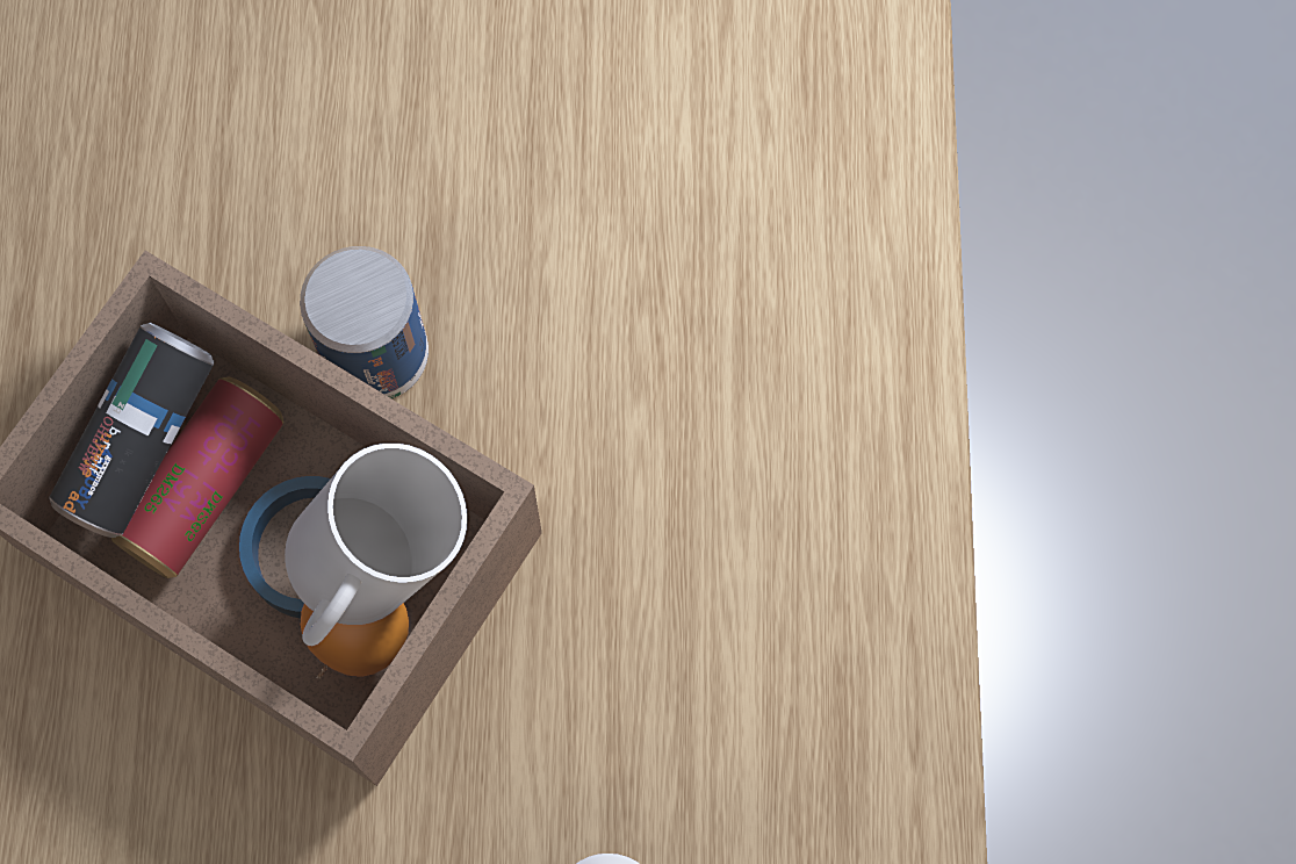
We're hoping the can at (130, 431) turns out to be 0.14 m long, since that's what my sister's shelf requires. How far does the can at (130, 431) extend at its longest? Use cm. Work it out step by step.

Distance: about 124.4 cm
Opposite edges: (80, 525), (180, 338)
Size in the image = sqrt((180 - 80)^2 + (525 - 338)^2) = 212 px
Focal length: about 1960 px
Actual size = distance * size in the image / focal length = 124.4 * 212 / 1960 = 13.5 cm
